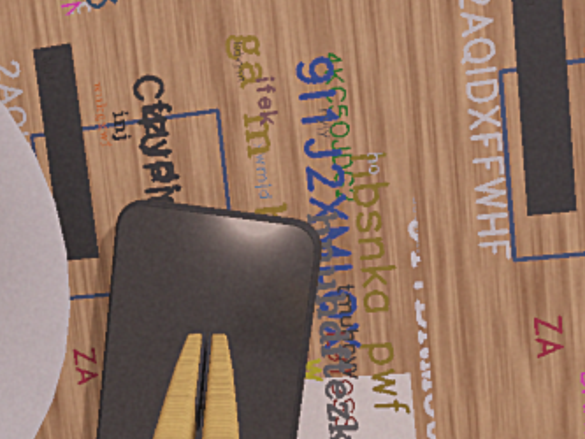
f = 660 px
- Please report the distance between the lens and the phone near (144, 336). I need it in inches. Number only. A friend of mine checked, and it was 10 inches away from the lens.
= 10
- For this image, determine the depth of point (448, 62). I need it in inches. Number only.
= 9.6
